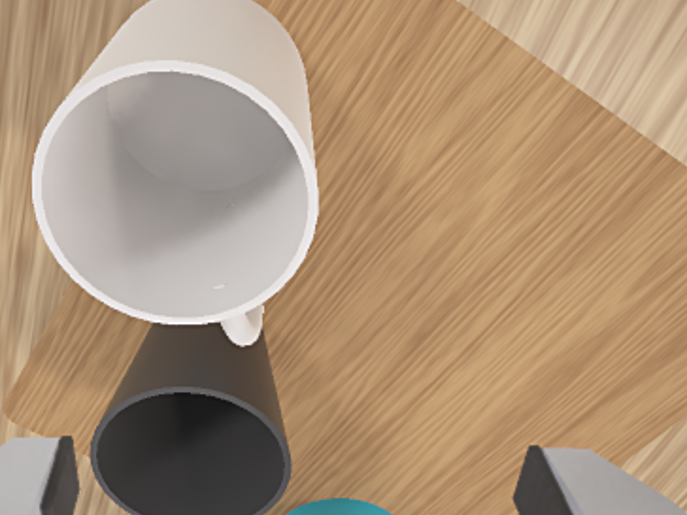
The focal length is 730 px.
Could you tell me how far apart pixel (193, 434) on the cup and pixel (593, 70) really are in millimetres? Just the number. 248
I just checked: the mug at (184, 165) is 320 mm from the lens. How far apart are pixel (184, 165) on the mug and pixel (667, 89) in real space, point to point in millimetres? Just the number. 200
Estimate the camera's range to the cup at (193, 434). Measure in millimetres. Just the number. 353
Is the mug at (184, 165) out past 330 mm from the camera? no
